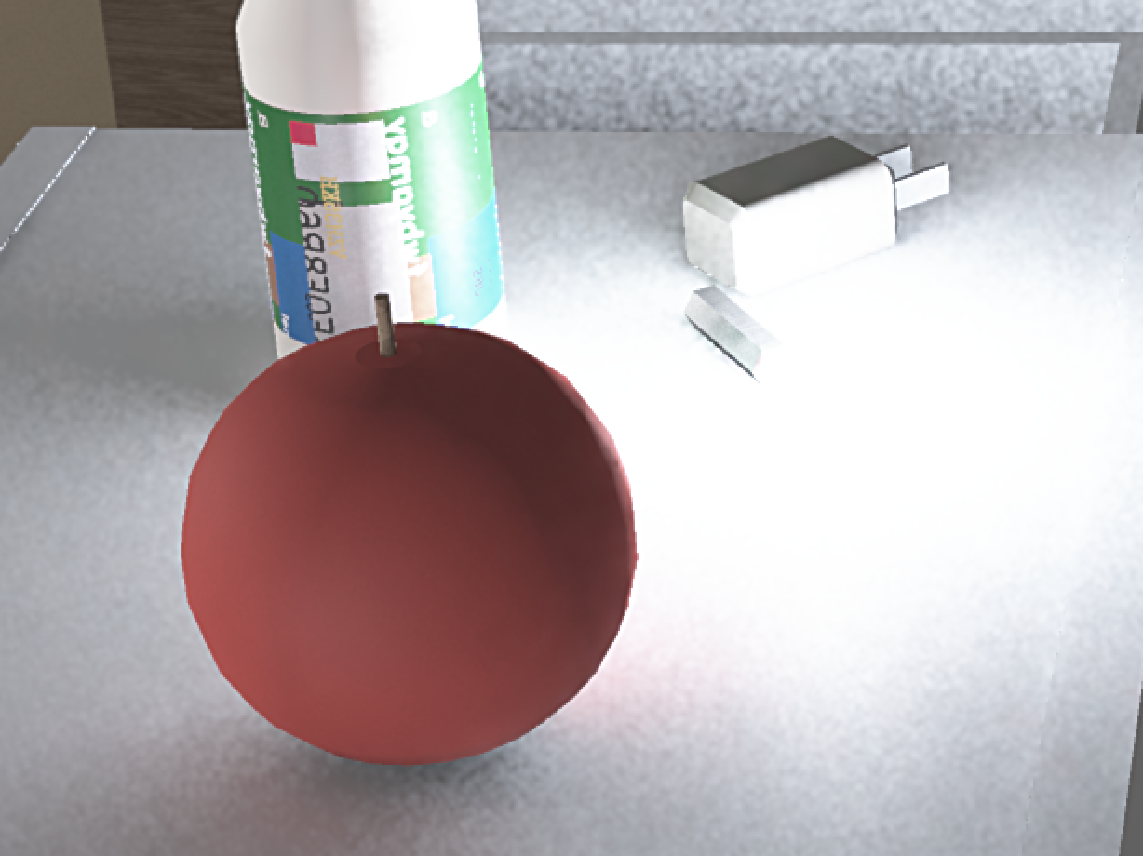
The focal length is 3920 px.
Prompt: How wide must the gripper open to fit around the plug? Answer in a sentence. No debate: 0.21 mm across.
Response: About 27 mm, going by the photo. Is 0.21 mm a typo?

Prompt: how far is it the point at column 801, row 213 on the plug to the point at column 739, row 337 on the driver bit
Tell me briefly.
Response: Estimated: 40 mm.

